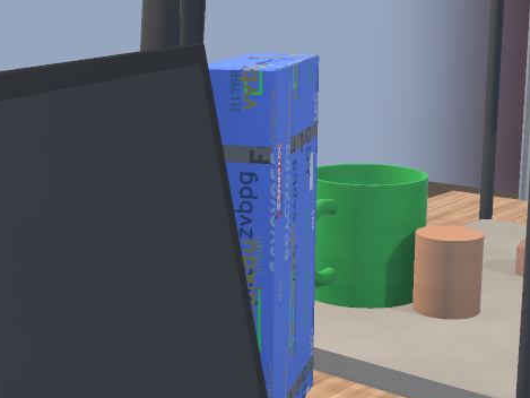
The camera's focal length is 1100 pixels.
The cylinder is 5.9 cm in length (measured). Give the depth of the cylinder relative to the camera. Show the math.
Physical size = 5.9 cm (as stated)
Endpoints: (446, 318), (450, 226)
Size in pixels = sqrt((450 - 446)^2 + (318 - 226)^2) = 92 px
Depth = focal length * physical size / size in pixels = 1100 * 5.9 / 92 = 70.5 cm
